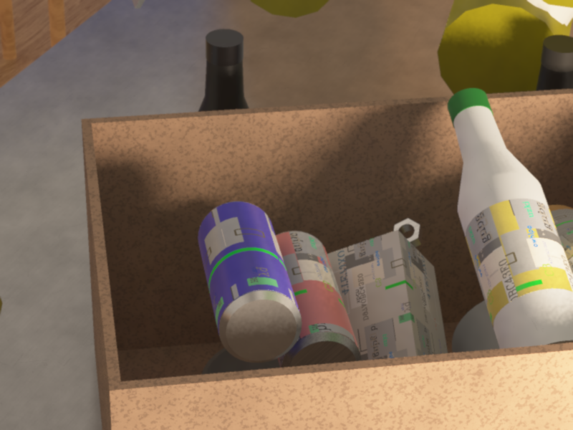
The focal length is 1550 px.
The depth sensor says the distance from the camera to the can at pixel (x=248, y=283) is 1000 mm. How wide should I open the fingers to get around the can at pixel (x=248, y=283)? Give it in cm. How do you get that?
Depth = 100.0 cm (from the question)
Edge pixels: (210, 293), (286, 269)
Apparent size = sqrt((286 - 210)^2 + (293 - 269)^2) = 80 px
Physical size = depth * apparent size / focal length = 100.0 * 80 / 1550 = 5.2 cm
